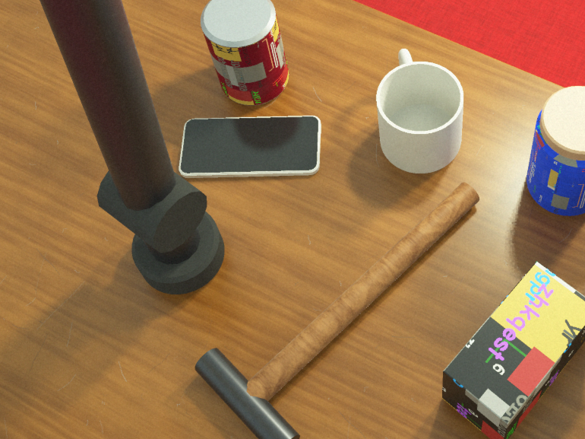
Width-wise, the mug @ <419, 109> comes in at 9 centimetres.
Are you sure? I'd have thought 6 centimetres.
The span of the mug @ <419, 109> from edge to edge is 9 centimetres.
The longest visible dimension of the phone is 14 centimetres.
